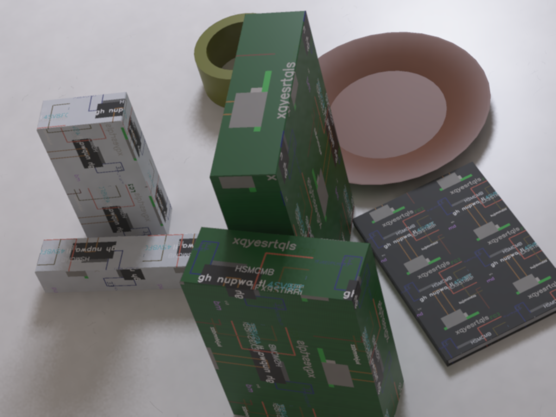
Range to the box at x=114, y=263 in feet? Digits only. 4.8
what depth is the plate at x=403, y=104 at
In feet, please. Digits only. 5.1
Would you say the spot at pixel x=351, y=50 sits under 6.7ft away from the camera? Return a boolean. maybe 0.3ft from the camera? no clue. true
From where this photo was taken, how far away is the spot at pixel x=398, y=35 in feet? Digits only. 5.3
